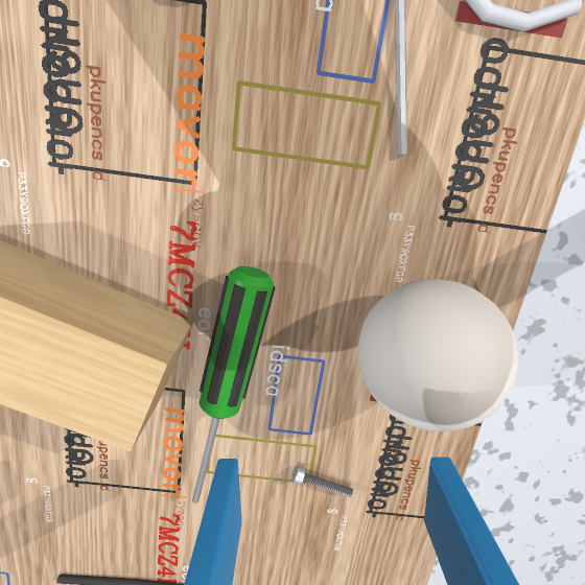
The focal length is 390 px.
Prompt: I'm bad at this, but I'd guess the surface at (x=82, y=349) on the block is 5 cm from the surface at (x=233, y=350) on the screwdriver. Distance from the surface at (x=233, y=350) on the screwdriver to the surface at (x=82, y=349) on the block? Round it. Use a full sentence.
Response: As the crow flies, the surface at (x=82, y=349) on the block to the surface at (x=233, y=350) on the screwdriver is 6 cm.

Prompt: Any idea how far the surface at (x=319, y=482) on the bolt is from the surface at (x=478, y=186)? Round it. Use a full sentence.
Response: The distance from the surface at (x=319, y=482) on the bolt to the surface at (x=478, y=186) is 17 cm.

